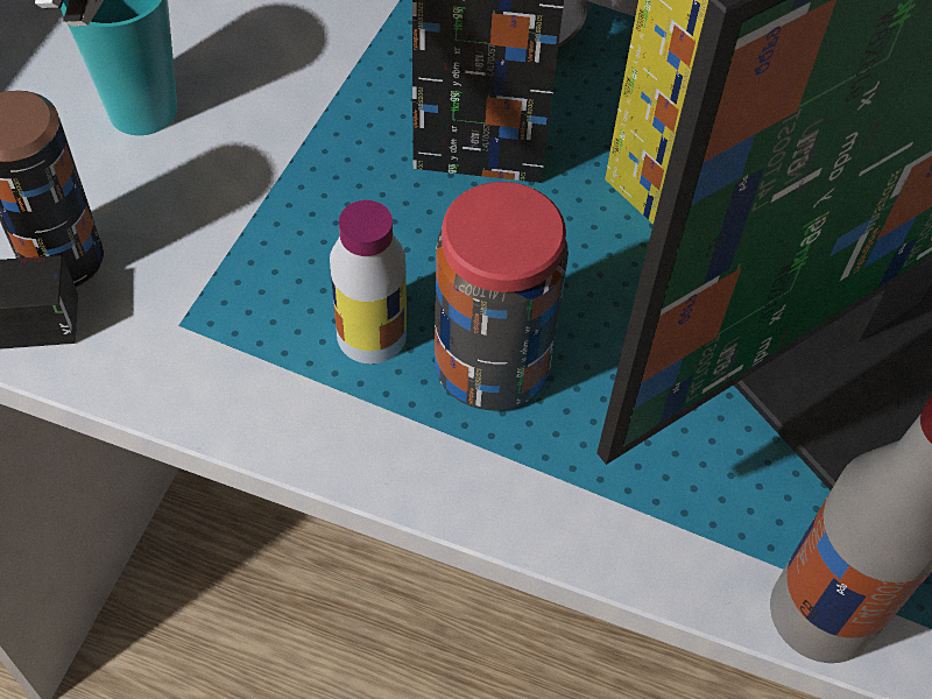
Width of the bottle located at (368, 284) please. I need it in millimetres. approximately 42 millimeters
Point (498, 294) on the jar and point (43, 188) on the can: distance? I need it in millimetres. approximately 275 millimeters
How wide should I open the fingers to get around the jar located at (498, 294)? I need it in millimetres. approximately 69 millimeters
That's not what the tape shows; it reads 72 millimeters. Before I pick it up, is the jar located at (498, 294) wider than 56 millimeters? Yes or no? yes
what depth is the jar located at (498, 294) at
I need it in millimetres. approximately 722 millimeters
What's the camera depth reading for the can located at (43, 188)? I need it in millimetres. approximately 783 millimeters
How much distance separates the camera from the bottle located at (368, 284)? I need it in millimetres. approximately 774 millimeters
